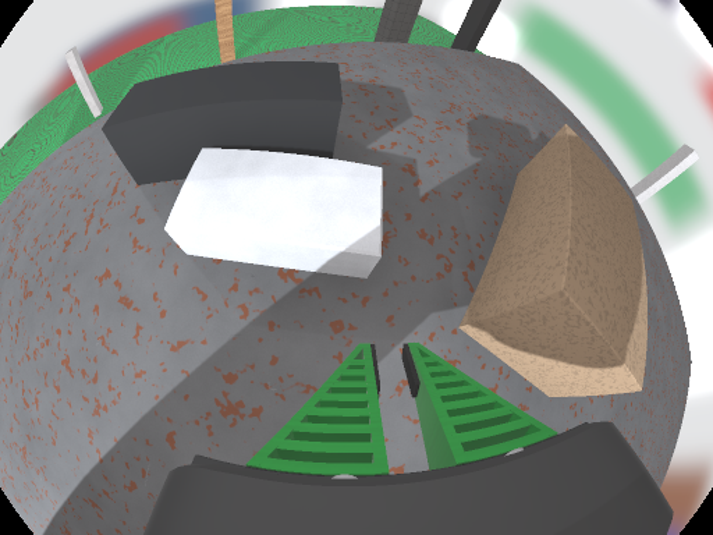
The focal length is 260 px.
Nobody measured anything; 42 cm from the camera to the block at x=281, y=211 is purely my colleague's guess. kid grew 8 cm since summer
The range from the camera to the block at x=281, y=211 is 12 cm.
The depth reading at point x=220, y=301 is 13 cm.
